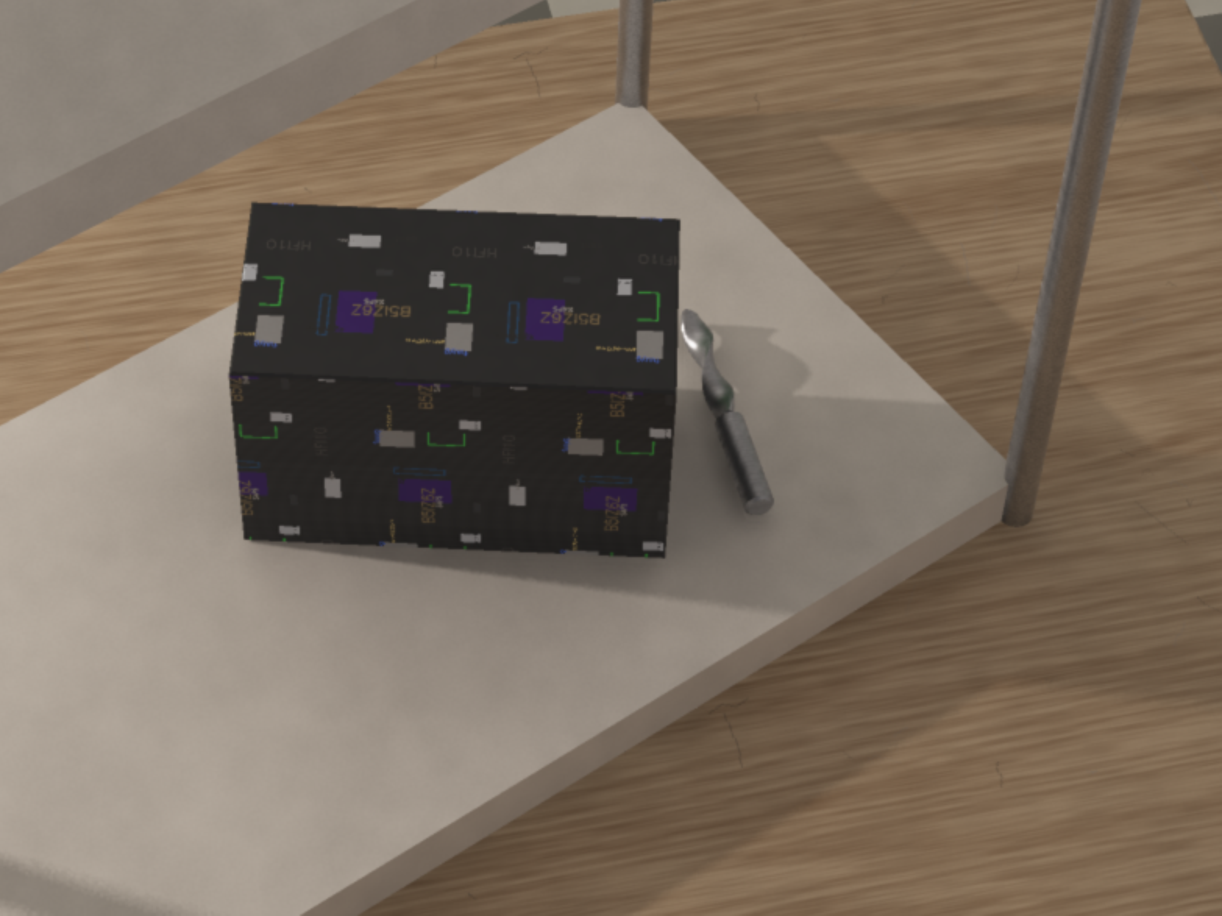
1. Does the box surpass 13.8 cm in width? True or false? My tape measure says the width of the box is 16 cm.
True.
